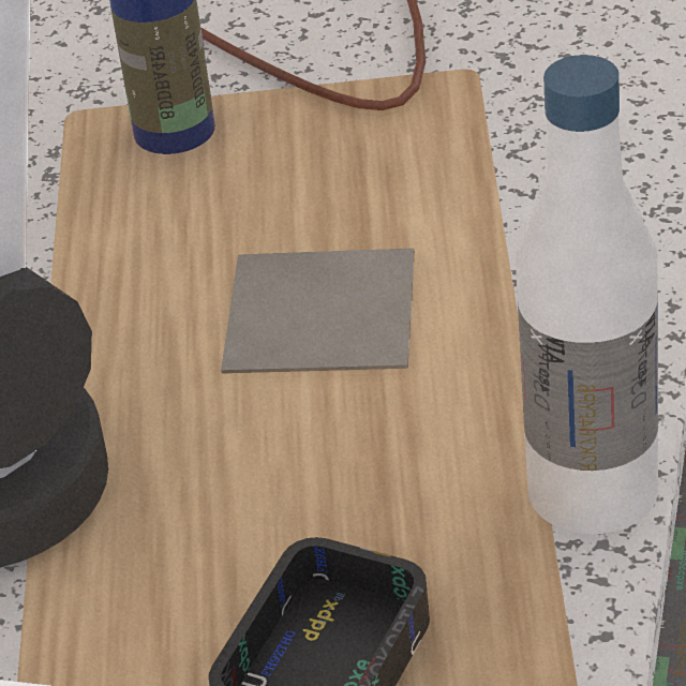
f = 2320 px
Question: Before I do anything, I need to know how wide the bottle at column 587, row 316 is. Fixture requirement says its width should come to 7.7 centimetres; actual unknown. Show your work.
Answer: Depth ≈ 99.2 cm
Endpoints: (518, 294), (657, 294)
Size in the image = 657 - 518 = 139 px
Real size = depth × size in the image / focal length = 99.2 × 139 / 2320 = 5.9 cm
